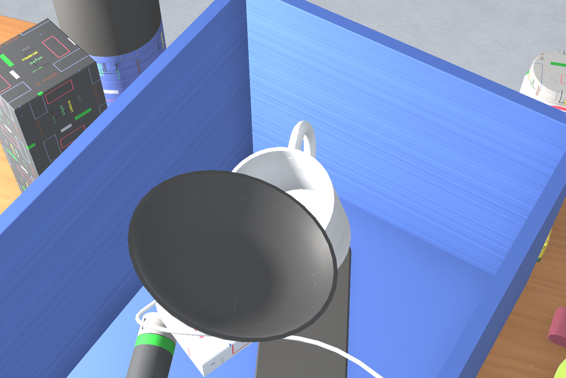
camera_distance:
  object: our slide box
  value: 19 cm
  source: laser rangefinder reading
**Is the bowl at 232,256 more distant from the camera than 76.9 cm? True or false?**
False.

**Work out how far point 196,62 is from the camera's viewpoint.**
68.2 cm.

